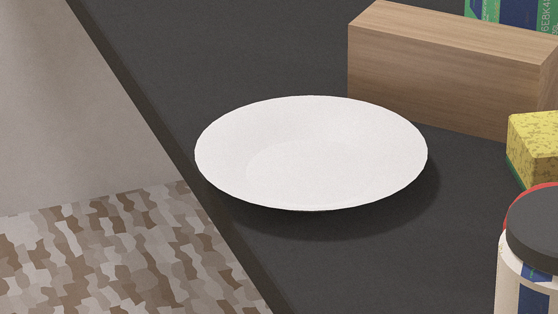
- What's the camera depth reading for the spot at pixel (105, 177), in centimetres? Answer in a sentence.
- The camera depth at the spot at pixel (105, 177) is 242.6 cm.
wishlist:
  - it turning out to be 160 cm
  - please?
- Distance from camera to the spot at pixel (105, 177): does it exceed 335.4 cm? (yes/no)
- No.
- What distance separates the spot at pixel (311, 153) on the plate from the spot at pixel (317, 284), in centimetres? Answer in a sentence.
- In the real scene, the spot at pixel (311, 153) on the plate and the spot at pixel (317, 284) are separated by 16.7 cm, point to point.
